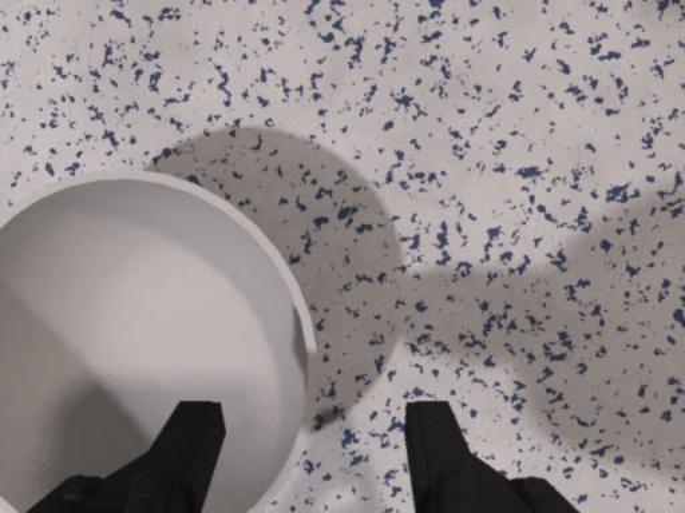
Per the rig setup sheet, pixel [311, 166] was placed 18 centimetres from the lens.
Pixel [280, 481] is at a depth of 13 centimetres.
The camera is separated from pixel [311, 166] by 18 centimetres.
